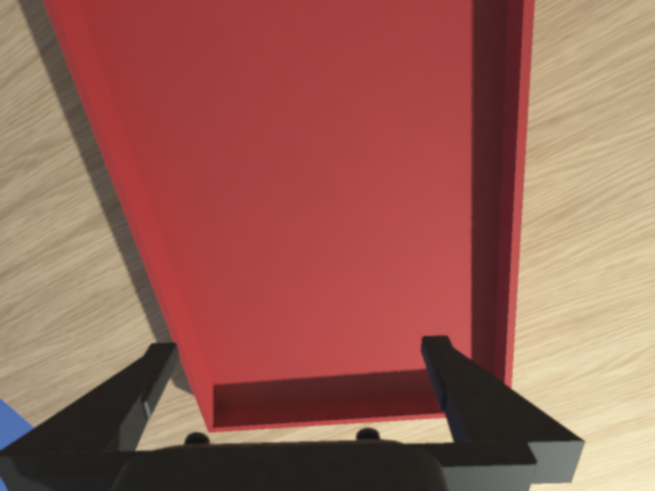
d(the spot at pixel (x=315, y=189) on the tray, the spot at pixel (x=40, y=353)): 25 centimeters
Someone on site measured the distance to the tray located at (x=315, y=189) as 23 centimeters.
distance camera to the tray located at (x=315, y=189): 23 centimeters
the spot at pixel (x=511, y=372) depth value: 25 centimeters
